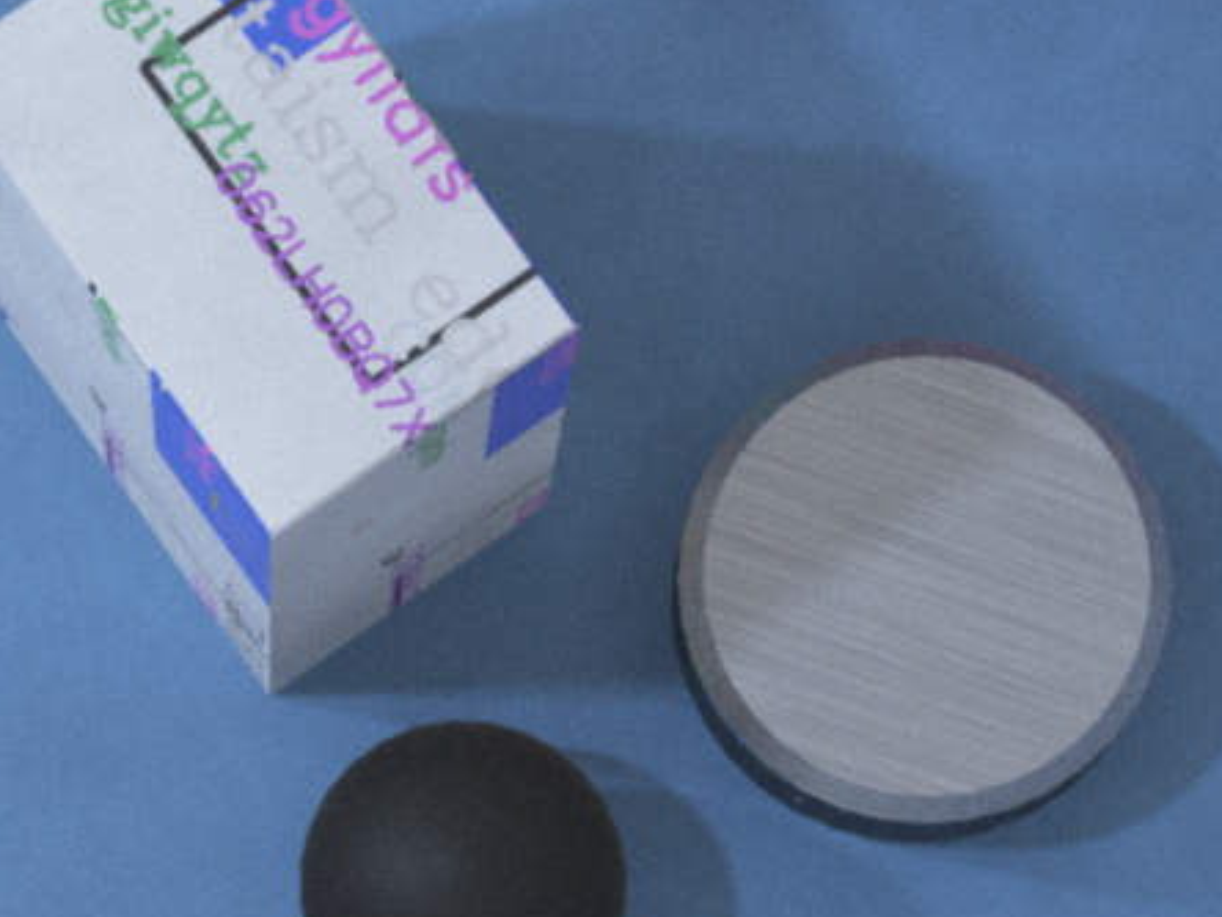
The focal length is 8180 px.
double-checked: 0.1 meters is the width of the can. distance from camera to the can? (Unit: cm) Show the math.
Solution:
Physical size = 10.0 cm (as stated)
Opposite edges: (716, 455), (1122, 725)
Apparent size = √((1122 - 716)² + (725 - 455)²) = 488 px
Depth = focal length × physical size / apparent size = 8180 × 10.0 / 488 = 167.6 cm
